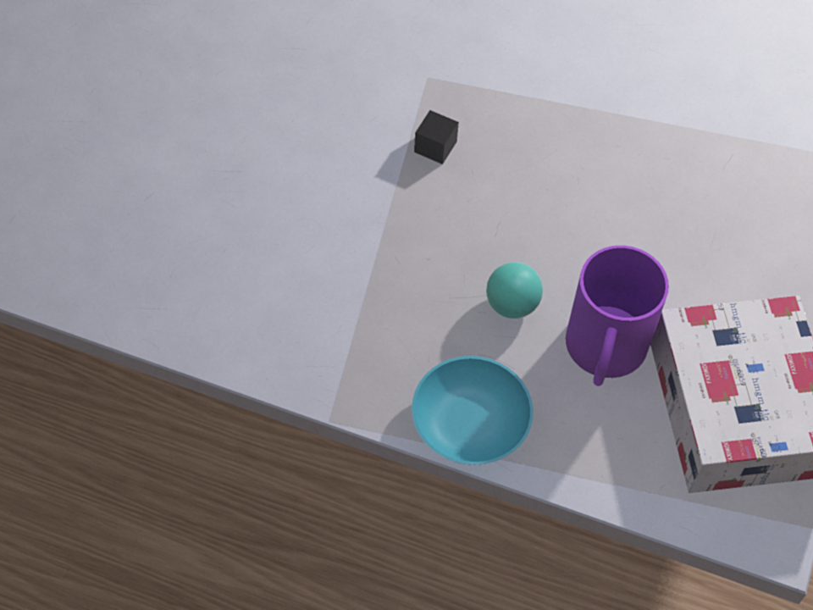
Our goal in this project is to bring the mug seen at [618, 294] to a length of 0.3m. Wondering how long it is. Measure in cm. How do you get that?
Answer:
Depth ~ 141.2 cm
Opposite edges: (593, 374), (636, 247)
Apparent size = sqrt((636 - 593)**2 + (374 - 247)**2) = 134 px
Focal length ~ 1450 px
True size = depth * apparent size / focal length = 141.2 * 134 / 1450 = 13.0 cm
